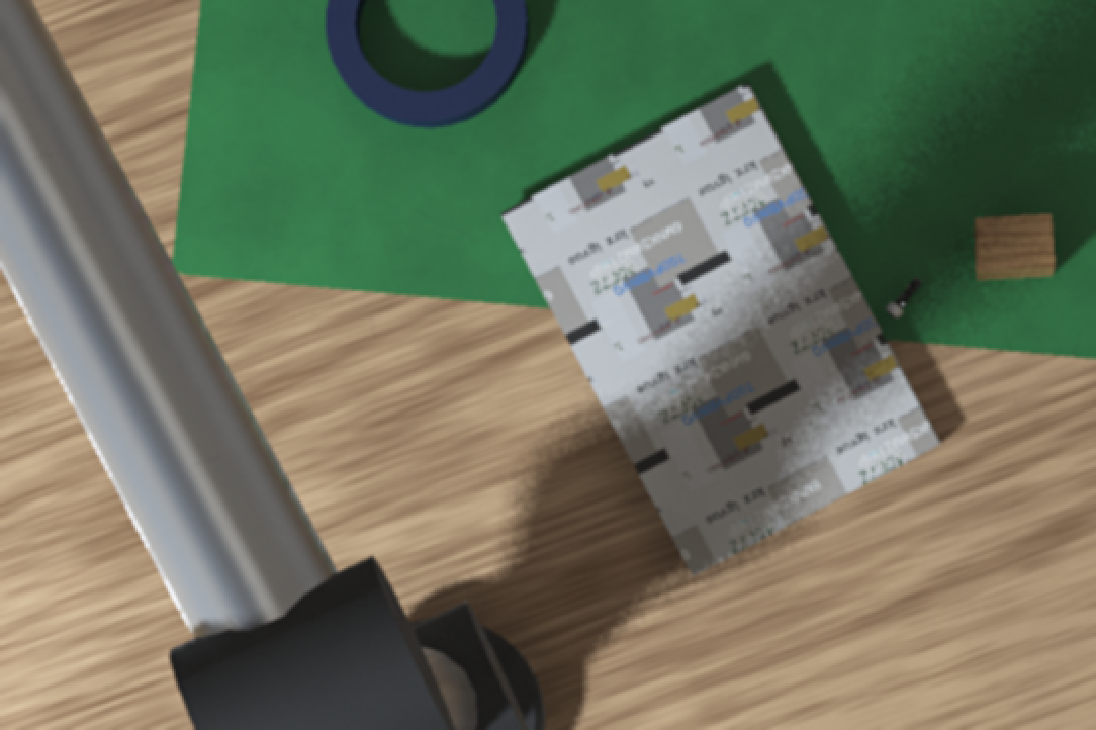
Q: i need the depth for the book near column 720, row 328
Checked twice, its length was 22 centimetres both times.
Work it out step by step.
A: True size = 22.0 cm (as stated)
Edge pixels: (624, 149), (816, 508)
Size in pixels = sqrt((816 - 624)^2 + (508 - 149)^2) = 407 px
Focal length: about 5020 px
Distance = focal length * true size / size in pixels = 5020 * 22.0 / 407 = 271.4 cm
